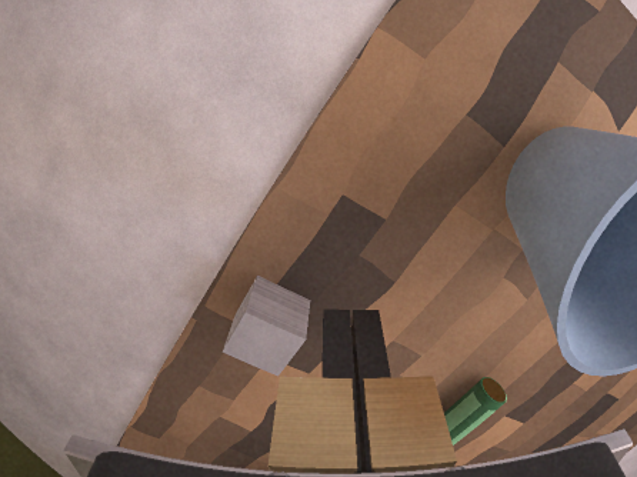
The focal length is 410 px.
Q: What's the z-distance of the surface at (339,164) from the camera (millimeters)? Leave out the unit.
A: 163
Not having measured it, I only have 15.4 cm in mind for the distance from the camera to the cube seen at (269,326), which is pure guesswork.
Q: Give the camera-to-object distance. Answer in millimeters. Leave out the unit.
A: 169
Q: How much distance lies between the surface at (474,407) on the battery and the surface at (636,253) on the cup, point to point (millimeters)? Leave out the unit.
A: 123
